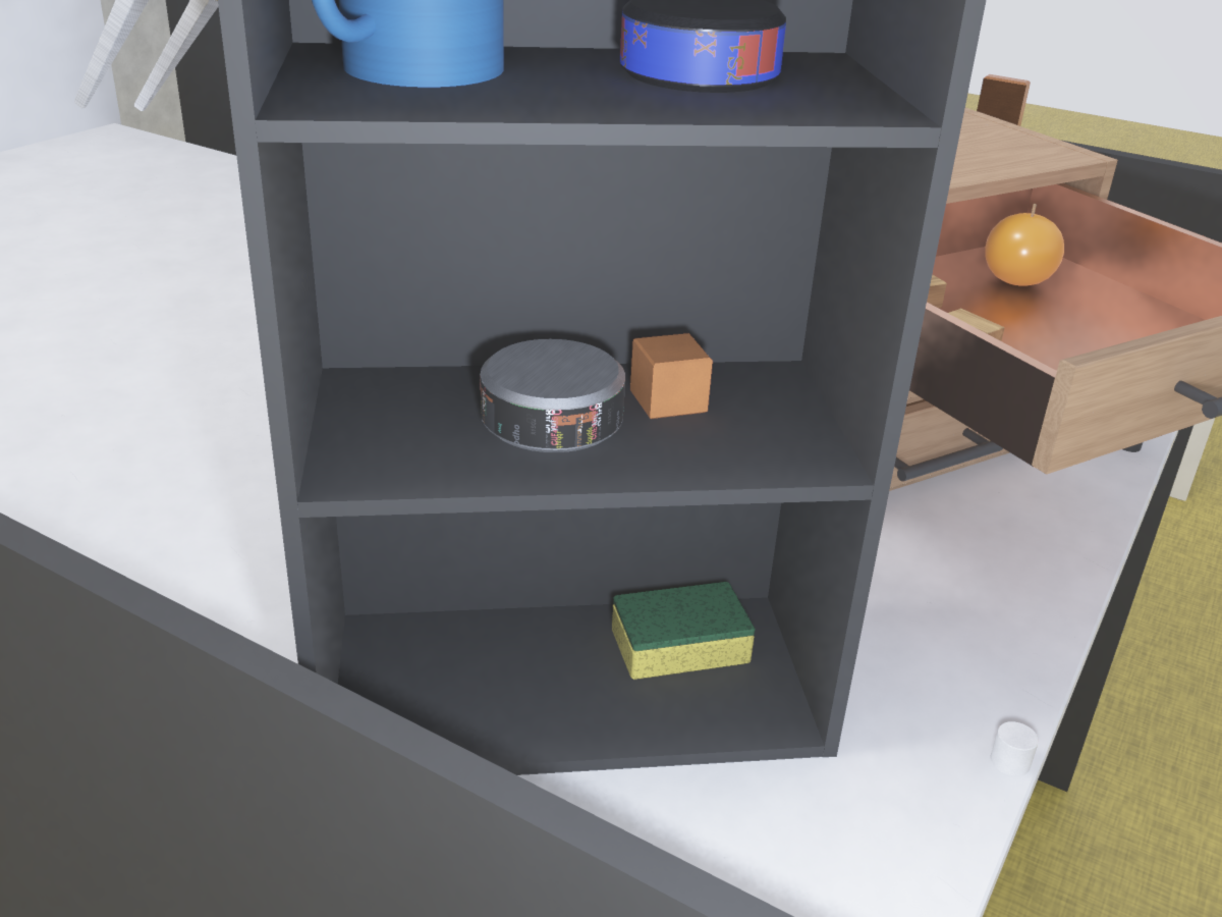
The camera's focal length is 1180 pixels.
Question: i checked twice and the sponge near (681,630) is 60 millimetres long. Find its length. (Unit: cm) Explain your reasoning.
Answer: True span = 6.0 cm (as stated)
Answer: 6.0 cm
